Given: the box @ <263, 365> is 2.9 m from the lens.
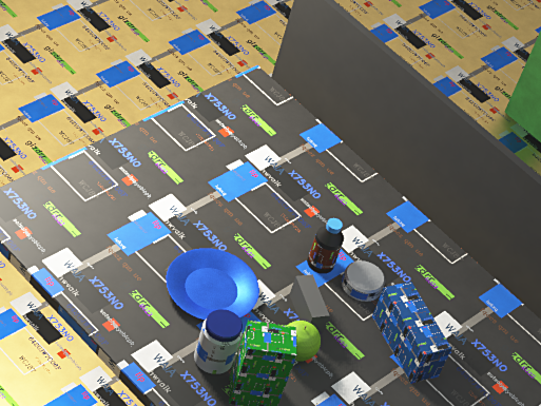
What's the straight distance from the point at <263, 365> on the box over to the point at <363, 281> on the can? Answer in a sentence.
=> The distance from the point at <263, 365> on the box to the point at <363, 281> on the can is 0.4 m.
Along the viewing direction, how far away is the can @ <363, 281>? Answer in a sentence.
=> The distance between the lens and the can @ <363, 281> is 3.22 m.
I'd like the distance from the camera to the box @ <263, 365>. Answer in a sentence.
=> The box @ <263, 365> has a depth from the camera of 2.9 m.
